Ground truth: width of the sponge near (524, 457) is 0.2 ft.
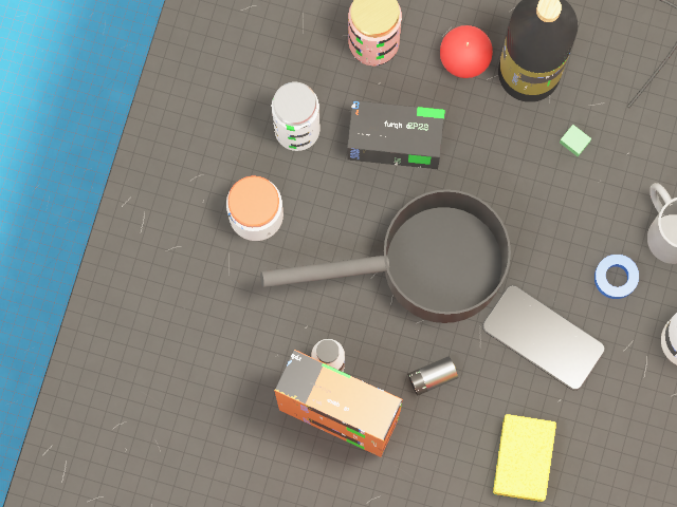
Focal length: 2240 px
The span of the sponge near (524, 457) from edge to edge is 0.2 ft.
